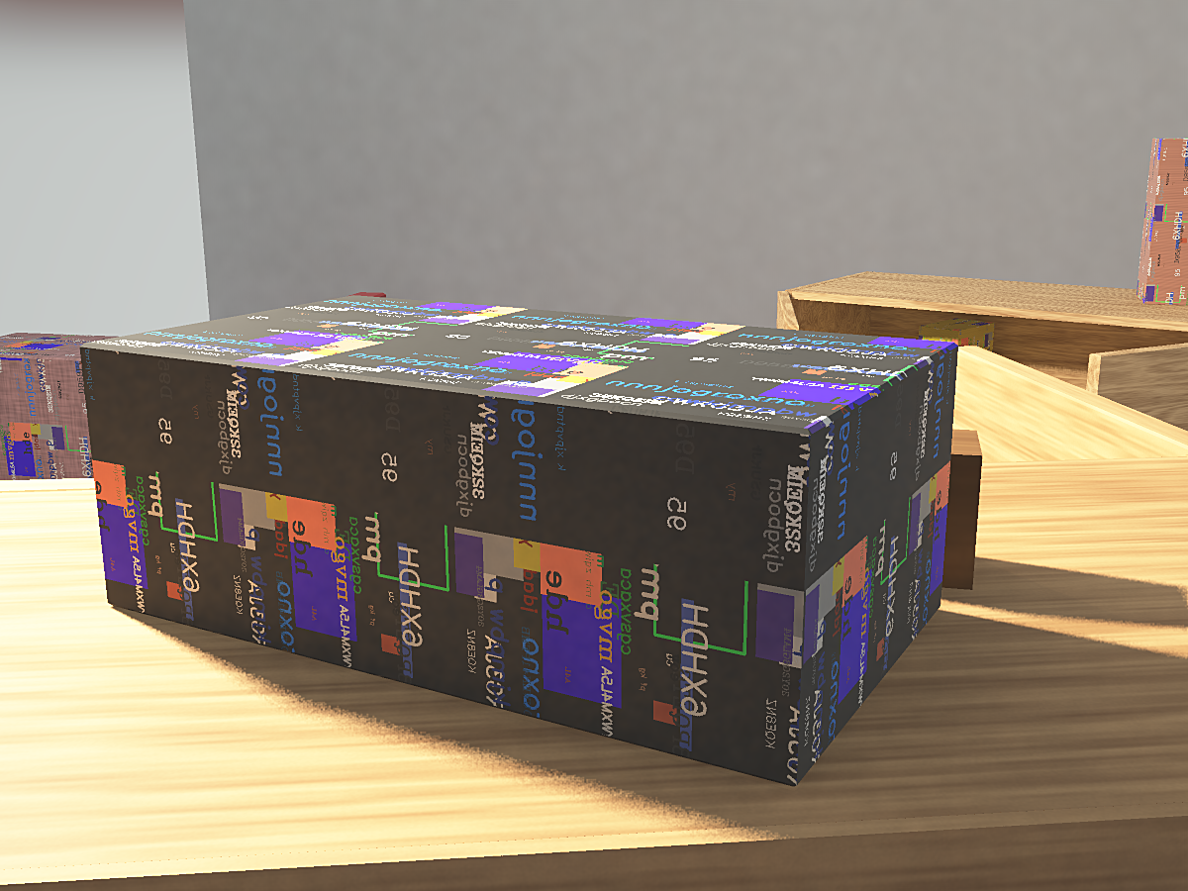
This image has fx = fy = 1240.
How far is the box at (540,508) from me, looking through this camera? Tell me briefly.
The box at (540,508) has a depth from the camera of 221 mm.
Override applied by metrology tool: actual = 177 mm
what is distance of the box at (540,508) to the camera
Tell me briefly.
The camera is separated from the box at (540,508) by 177 mm.
